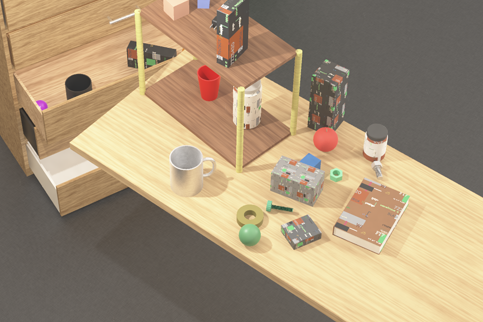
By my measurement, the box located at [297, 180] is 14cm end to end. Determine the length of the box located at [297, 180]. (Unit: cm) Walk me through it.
Physical size: about 14.0 cm (given)
No estimate is needed, so the answer is 14.0 cm.
